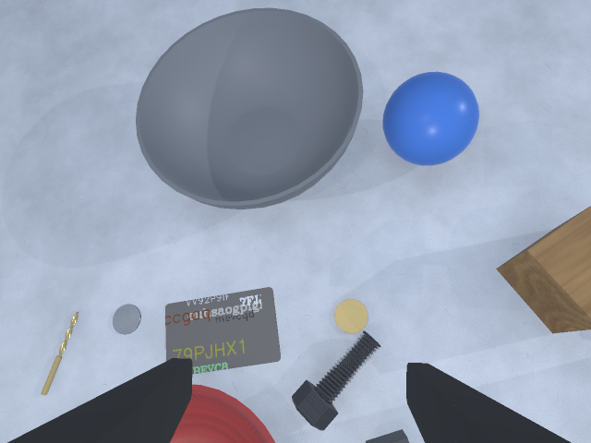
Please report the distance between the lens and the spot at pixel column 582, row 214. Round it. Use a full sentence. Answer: The scene depth at the spot at pixel column 582, row 214 is 9 in.
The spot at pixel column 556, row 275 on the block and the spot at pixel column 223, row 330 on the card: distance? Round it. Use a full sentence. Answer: The vector from the spot at pixel column 556, row 275 on the block to the spot at pixel column 223, row 330 on the card has a length of 9 in.
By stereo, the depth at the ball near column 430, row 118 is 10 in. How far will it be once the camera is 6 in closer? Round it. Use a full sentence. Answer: It works out to 4 in.
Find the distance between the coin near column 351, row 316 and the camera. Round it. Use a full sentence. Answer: The coin near column 351, row 316 is at a depth of 11 in.
